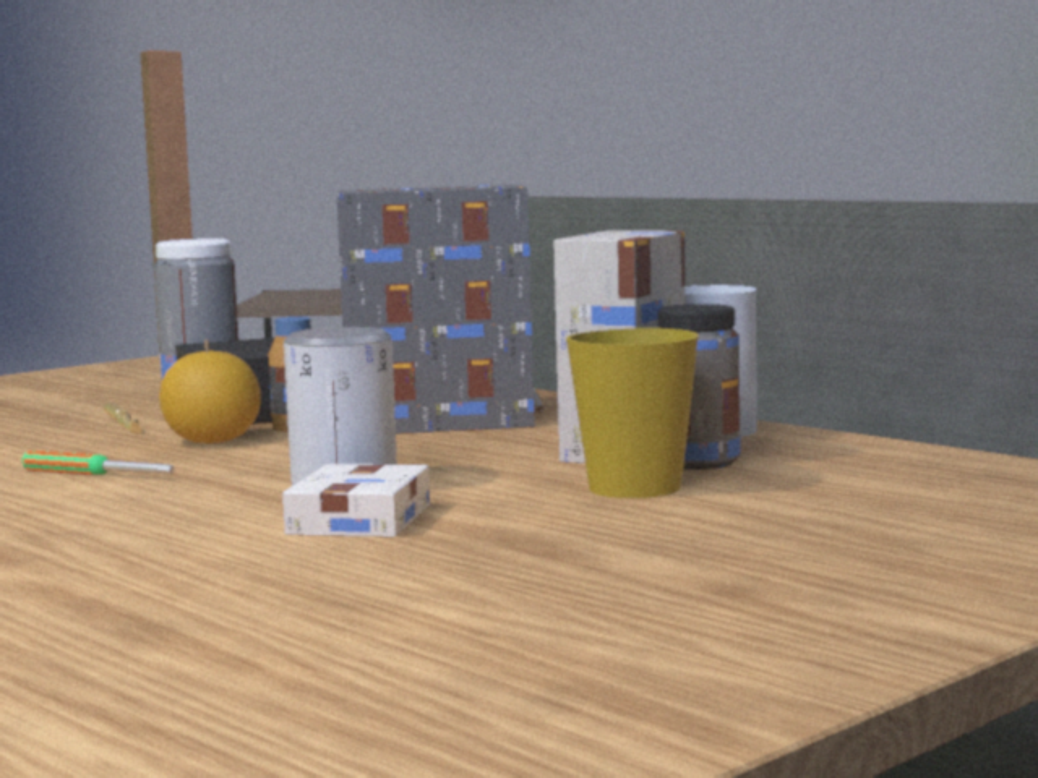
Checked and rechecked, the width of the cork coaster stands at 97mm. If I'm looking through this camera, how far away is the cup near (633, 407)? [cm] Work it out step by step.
Actual size ≈ 7.3 cm
Opposite edges: (578, 414), (688, 414)
Size in the image = 688 - 578 = 110 px
Focal length ≈ 1650 px
Depth = focal length × actual size / size in the image = 1650 × 7.3 / 110 = 109.5 cm
